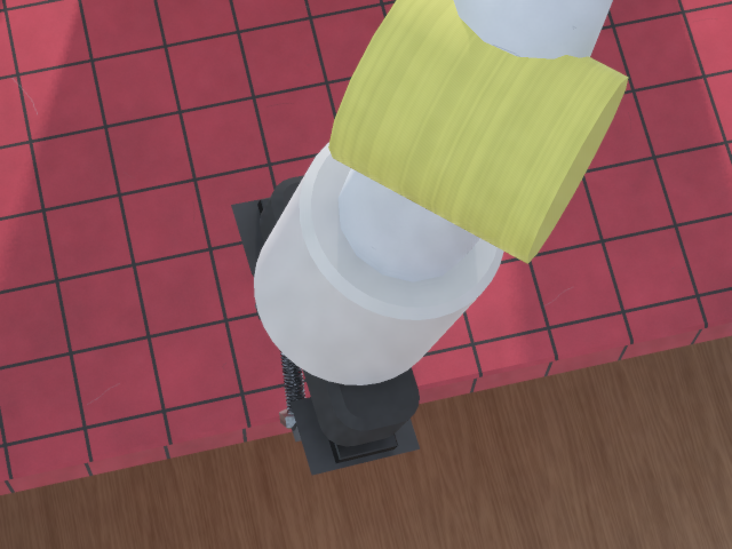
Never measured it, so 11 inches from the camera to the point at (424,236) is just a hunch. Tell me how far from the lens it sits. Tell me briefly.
Looks like 21.2 inches.

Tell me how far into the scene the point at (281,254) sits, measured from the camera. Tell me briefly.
23.3 inches, roughly.

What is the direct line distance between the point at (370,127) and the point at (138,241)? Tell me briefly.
That's roughly 20.4 inches.

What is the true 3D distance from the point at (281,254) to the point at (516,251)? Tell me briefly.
The distance is about 4.4 inches.

